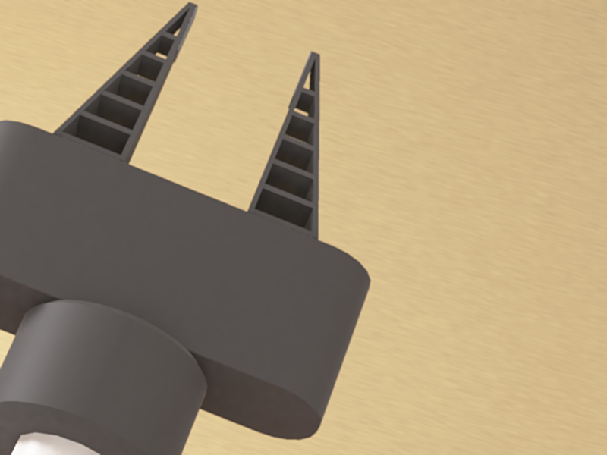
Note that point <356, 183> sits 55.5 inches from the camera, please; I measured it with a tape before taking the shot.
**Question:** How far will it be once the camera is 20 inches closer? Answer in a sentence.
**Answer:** It works out to 35.5 inches.

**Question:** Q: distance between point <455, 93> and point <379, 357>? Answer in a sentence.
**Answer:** I get 8.7 inches.

